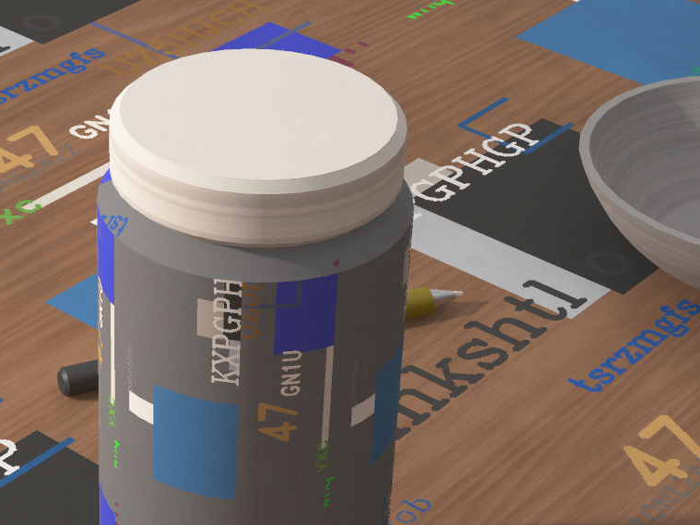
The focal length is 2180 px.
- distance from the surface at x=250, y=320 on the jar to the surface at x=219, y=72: 6 cm
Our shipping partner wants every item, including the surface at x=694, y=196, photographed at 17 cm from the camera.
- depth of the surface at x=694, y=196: 68 cm
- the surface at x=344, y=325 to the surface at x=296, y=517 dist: 5 cm
